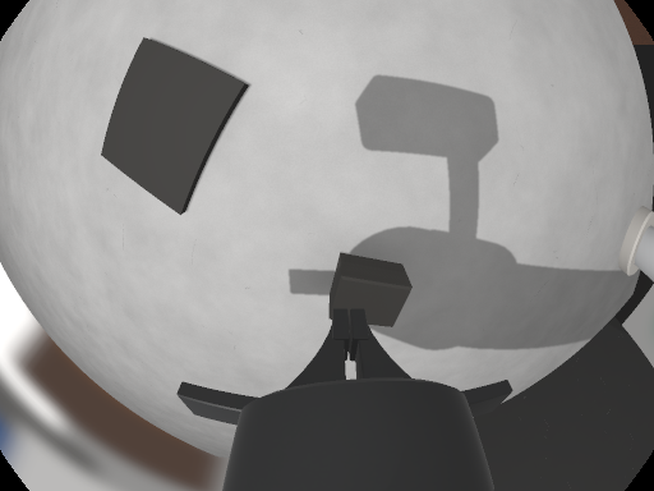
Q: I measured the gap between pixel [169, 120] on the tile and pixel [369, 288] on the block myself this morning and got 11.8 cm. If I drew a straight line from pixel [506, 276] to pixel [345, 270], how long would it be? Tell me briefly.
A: I get 10.8 cm.
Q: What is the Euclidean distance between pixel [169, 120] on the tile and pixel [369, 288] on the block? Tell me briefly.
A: It comes to 11.8 cm.
